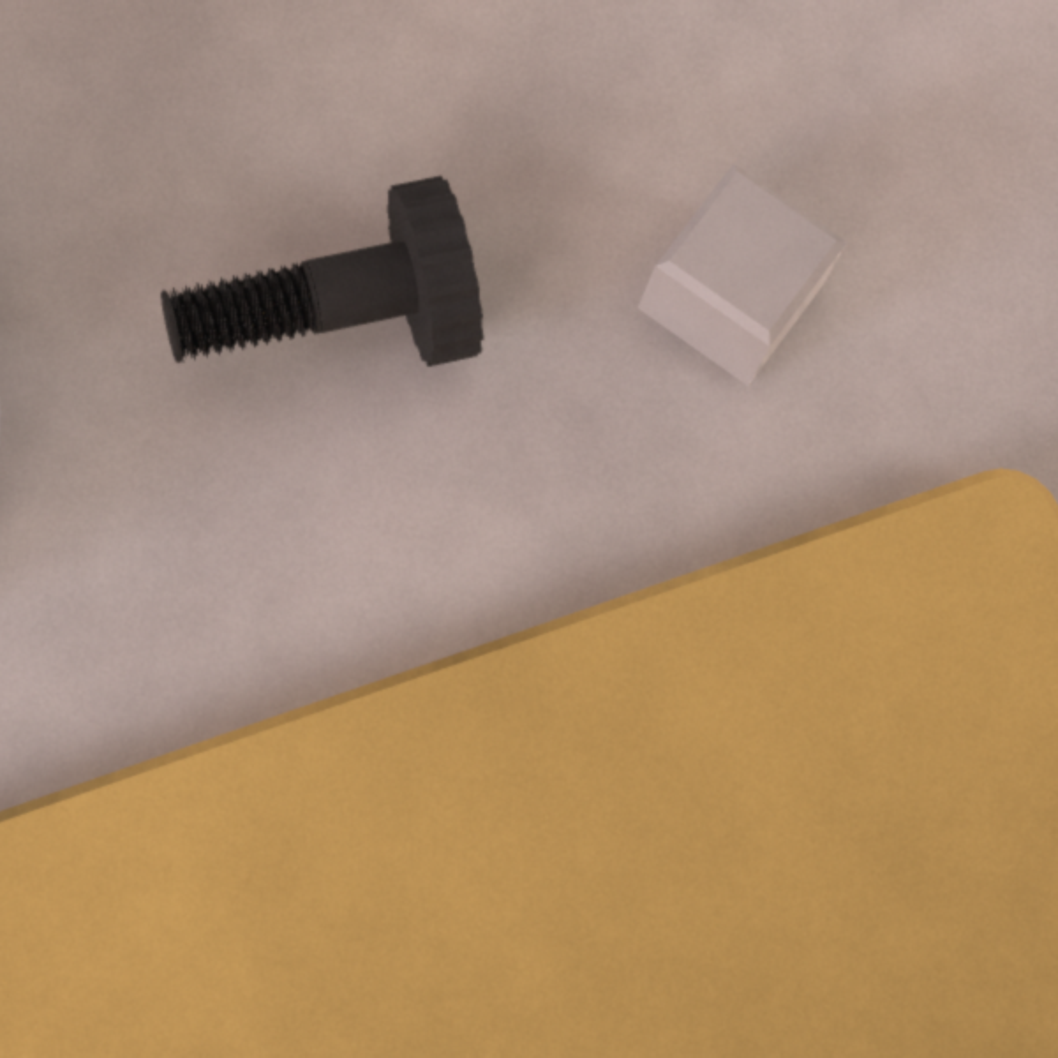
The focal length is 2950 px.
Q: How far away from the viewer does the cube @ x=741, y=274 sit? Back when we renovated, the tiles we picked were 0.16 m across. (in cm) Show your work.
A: True size ≈ 2.2 cm
Edge pixels: (681, 232), (799, 315)
Apparent size = sqrt((799 - 681)^2 + (315 - 232)^2) = 144 px
Distance = focal length * true size / apparent size = 2950 * 2.2 / 144 = 45.1 cm
